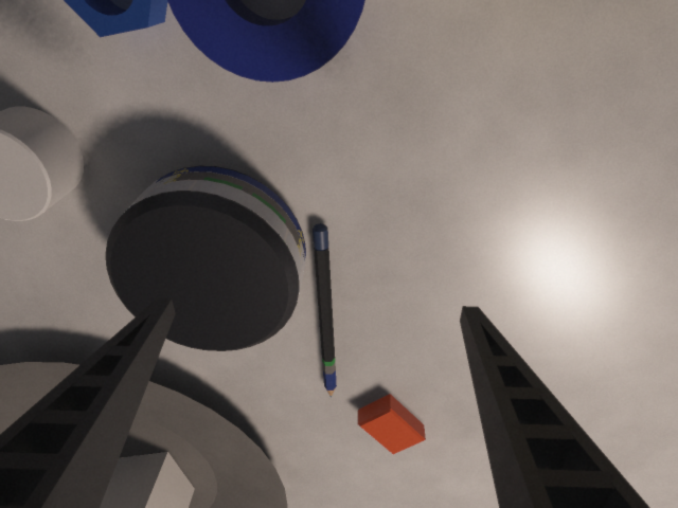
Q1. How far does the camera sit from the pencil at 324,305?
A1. 24.3 cm

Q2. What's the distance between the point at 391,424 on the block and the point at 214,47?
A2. 22 cm

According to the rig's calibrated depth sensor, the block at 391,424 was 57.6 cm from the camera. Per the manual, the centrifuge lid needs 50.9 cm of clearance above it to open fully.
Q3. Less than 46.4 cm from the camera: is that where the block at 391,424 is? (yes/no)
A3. no

